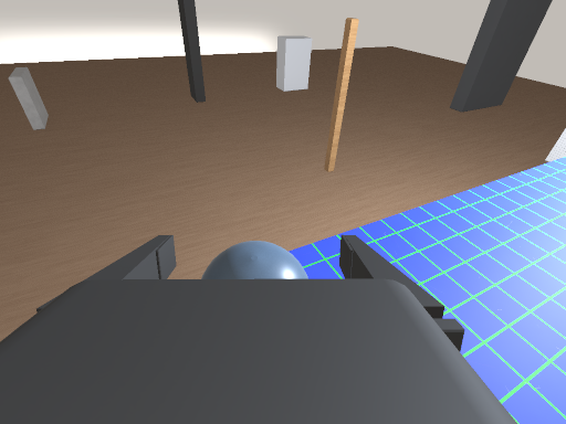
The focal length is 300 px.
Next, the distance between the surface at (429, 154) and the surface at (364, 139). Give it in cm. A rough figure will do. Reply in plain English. roughly 42 cm
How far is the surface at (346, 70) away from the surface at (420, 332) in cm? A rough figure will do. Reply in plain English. Around 145 cm.
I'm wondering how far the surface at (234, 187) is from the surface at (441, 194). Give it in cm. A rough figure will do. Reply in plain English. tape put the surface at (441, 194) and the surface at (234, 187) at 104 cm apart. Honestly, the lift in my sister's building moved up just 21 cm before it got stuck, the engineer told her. Straight line: 104 cm.
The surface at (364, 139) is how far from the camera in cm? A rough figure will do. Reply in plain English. The depth is 201 cm.
